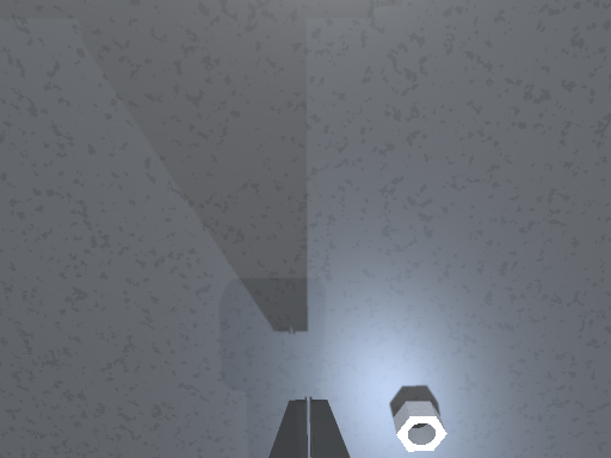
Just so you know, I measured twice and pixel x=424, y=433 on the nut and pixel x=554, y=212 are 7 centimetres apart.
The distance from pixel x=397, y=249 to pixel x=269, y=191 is 3 centimetres.
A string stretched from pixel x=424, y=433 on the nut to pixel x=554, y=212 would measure 7 centimetres.
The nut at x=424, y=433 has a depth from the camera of 13 centimetres.
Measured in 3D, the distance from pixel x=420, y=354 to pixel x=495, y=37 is 8 centimetres.
